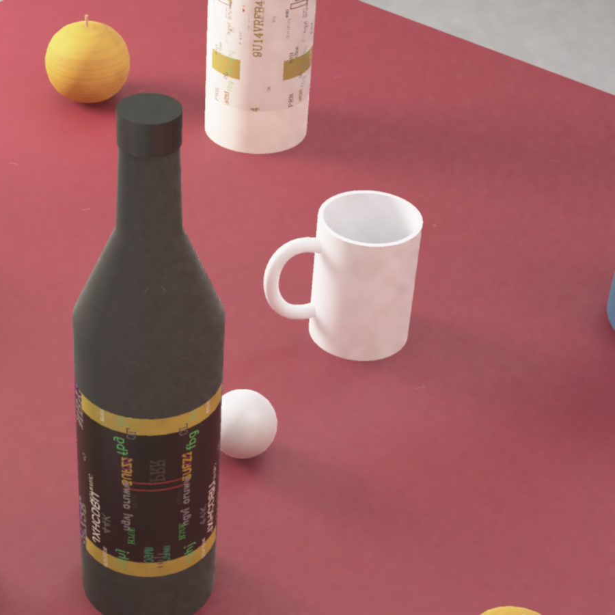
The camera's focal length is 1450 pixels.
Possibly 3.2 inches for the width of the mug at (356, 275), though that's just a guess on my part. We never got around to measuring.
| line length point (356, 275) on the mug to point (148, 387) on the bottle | 11.6 inches |
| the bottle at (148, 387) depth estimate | 27.6 inches |
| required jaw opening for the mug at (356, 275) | 3.9 inches |
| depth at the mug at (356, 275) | 37.7 inches |
